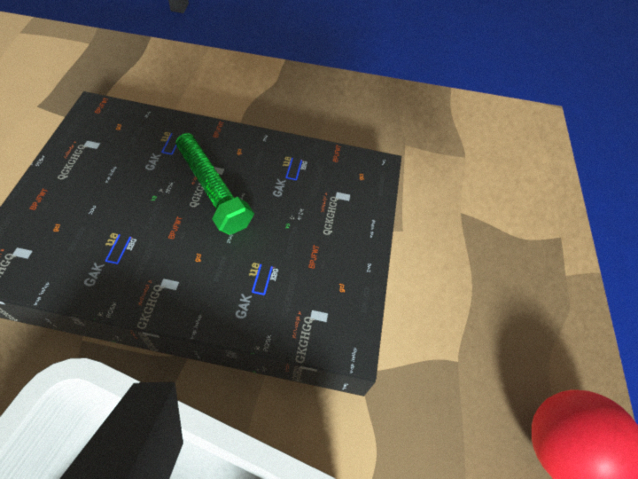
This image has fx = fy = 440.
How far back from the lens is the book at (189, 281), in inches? 7.5 inches.
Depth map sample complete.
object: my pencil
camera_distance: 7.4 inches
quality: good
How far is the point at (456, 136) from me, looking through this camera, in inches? 11.5 inches.
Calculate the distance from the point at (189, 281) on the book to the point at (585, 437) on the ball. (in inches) 6.6 inches.
